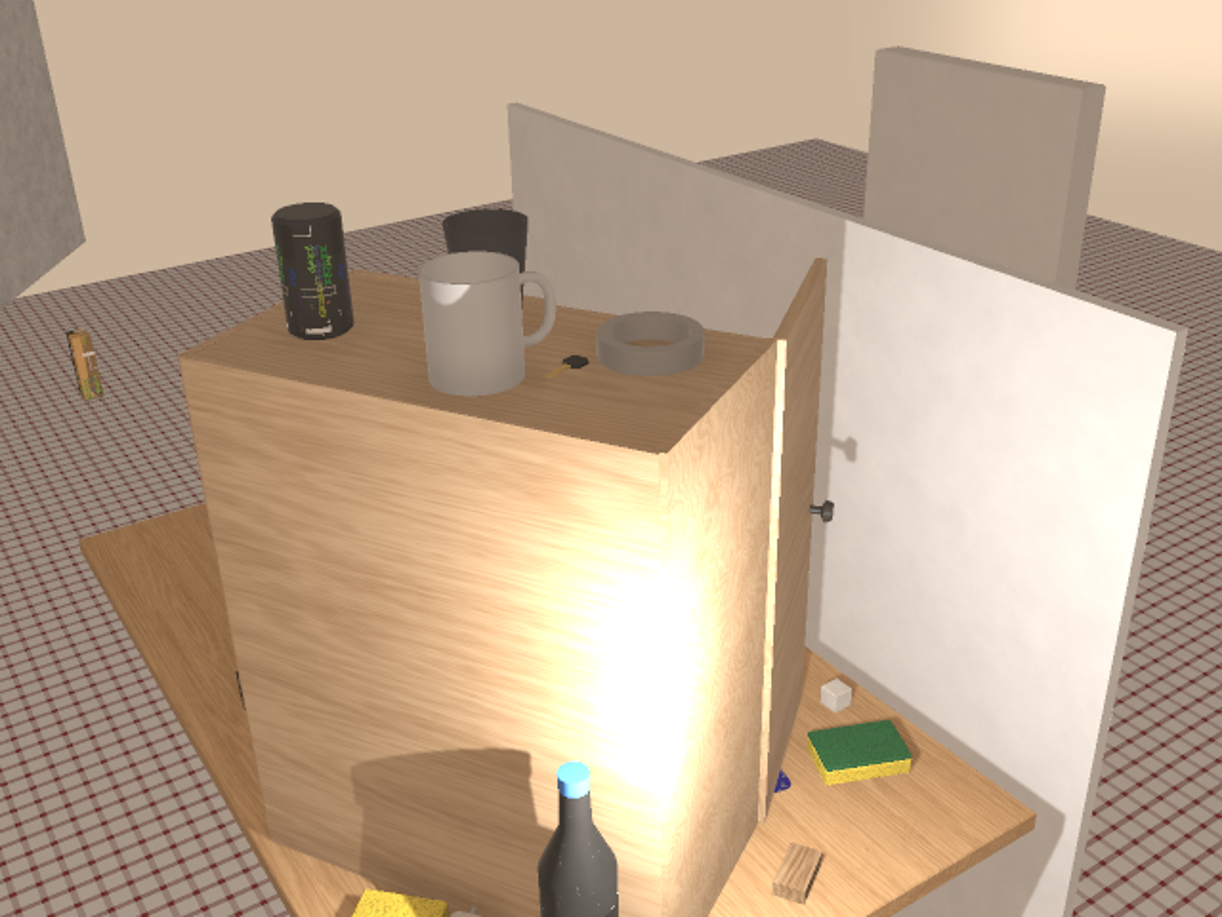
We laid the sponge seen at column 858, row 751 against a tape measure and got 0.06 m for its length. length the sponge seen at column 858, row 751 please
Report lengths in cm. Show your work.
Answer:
Physical size: about 6.0 cm (from the question)
There's nothing to calculate: the length is 6.0 cm.
